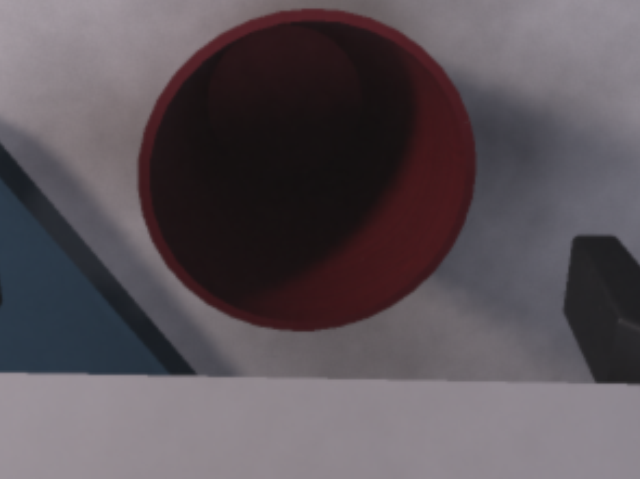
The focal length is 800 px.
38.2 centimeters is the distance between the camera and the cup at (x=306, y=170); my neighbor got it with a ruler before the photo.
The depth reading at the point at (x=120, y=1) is 34.5 centimeters.
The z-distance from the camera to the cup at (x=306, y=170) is 38.2 centimeters.
